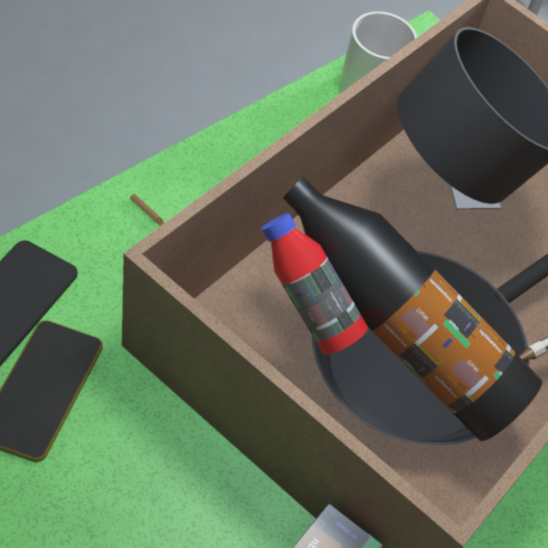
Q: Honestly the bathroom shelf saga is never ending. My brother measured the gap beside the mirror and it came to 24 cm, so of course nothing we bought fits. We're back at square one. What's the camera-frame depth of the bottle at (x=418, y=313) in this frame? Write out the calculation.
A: Real size ≈ 31.2 cm
Opposite edges: (293, 186), (517, 417)
Size in pixels = √((517 - 293)² + (417 - 186)²) = 322 px
Focal length ≈ 1040 px
Distance = focal length · real size / size in pixels = 1040 · 31.2 / 322 = 100.8 cm
